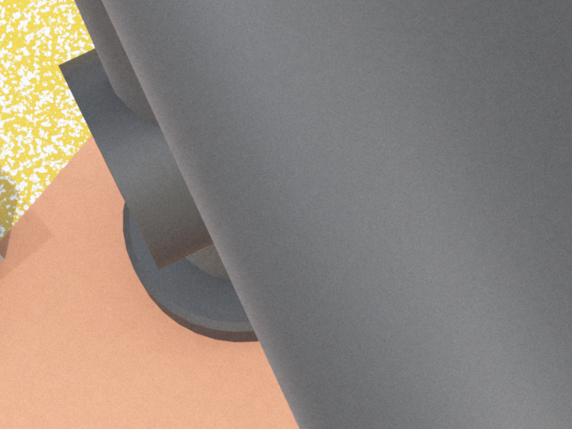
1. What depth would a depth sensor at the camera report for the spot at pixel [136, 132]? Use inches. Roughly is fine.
21 inches
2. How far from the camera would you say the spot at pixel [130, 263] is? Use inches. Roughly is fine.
29 inches
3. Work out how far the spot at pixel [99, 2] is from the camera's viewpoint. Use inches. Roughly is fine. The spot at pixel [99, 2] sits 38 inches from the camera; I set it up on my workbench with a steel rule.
38 inches
